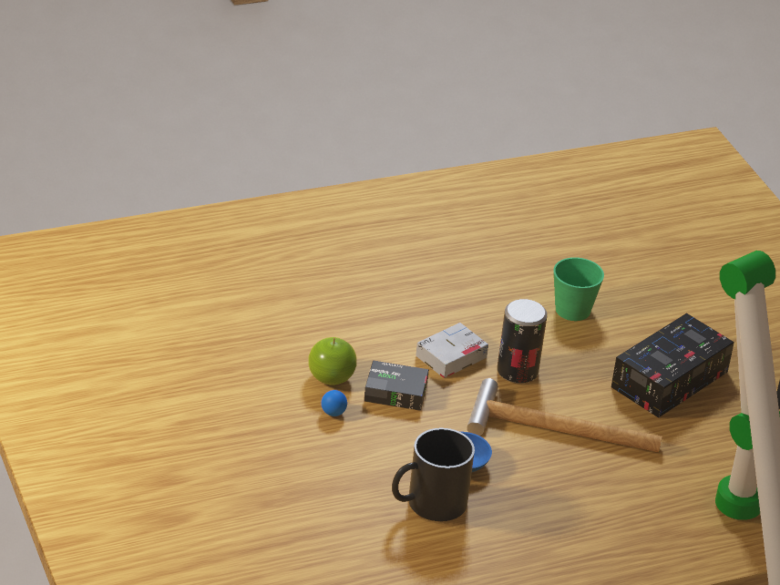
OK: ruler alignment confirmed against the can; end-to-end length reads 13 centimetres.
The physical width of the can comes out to 6 centimetres.
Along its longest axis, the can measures 13 centimetres.
